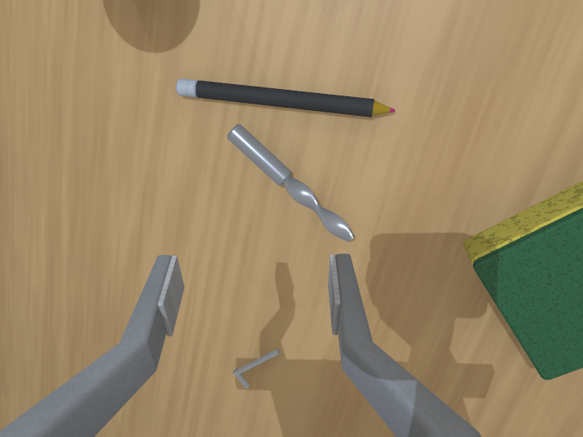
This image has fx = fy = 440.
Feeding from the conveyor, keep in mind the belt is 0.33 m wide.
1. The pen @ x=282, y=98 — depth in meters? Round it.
0.2
